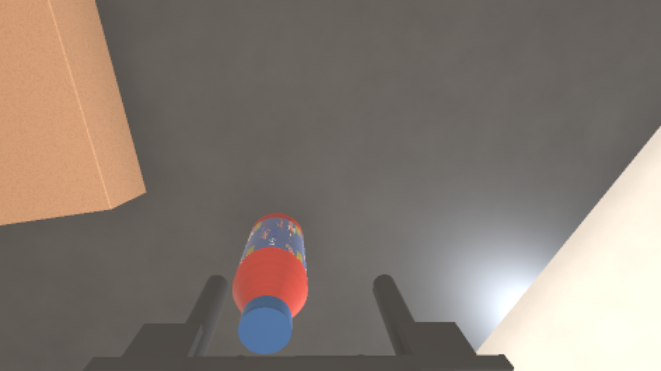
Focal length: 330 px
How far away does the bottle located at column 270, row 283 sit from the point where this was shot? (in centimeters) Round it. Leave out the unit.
20
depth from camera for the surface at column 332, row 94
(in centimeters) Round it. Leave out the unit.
30
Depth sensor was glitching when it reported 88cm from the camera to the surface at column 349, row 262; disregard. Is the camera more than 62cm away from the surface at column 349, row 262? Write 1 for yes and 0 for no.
0
